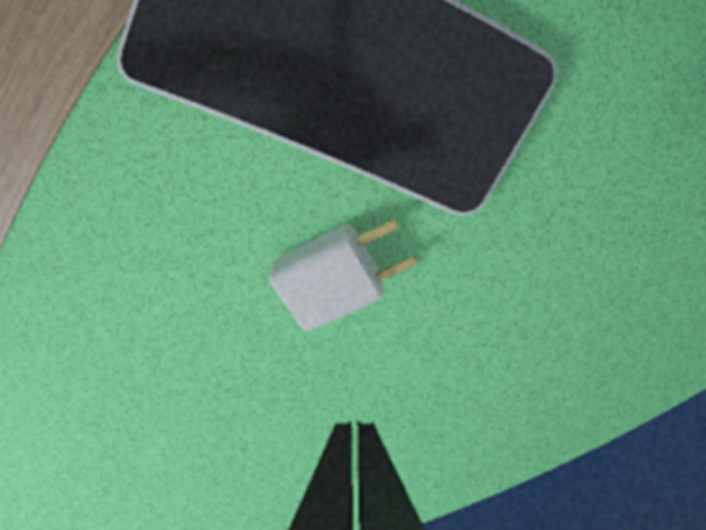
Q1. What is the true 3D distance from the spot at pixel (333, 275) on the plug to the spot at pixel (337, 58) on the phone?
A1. 3.3 inches

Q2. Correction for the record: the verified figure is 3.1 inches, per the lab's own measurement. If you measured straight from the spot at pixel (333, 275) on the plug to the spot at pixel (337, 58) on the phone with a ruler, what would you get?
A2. 3.1 inches

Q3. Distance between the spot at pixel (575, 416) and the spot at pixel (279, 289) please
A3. 7.1 inches

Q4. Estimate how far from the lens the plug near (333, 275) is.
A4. 8.1 inches

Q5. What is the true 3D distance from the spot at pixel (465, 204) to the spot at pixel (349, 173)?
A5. 1.8 inches

